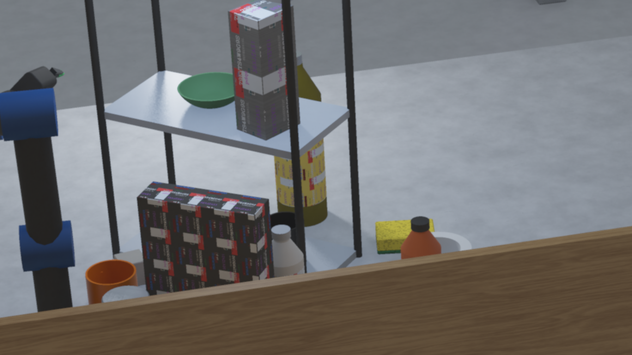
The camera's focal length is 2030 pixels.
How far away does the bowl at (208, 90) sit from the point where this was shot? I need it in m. 3.38
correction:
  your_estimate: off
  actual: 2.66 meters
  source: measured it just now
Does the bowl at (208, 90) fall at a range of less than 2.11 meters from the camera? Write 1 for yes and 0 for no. 0
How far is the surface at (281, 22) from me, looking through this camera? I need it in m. 2.49
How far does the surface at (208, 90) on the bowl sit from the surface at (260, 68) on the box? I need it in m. 0.19
